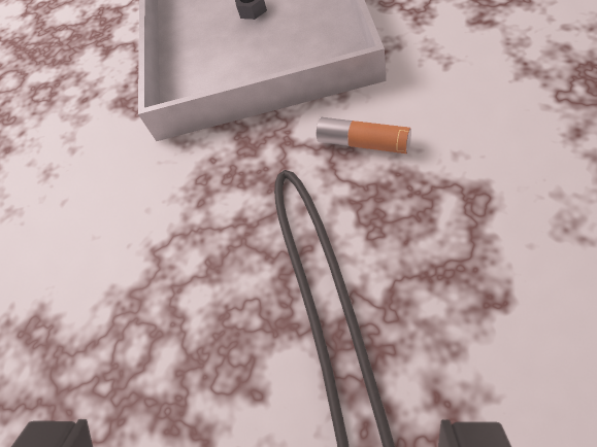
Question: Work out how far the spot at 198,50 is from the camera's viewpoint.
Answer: Approximately 44.4 centimetres.

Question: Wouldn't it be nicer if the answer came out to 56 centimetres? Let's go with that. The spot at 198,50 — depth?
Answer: 44.4 centimetres or so.

